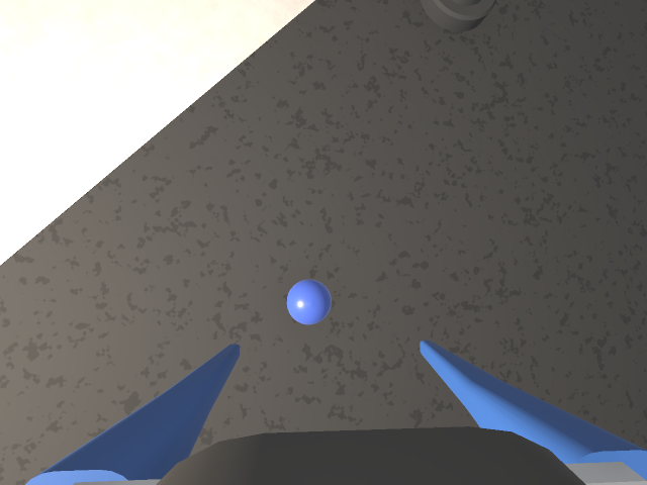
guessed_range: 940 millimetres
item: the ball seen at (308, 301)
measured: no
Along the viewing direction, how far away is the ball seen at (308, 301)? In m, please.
0.27

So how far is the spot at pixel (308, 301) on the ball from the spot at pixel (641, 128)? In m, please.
0.481

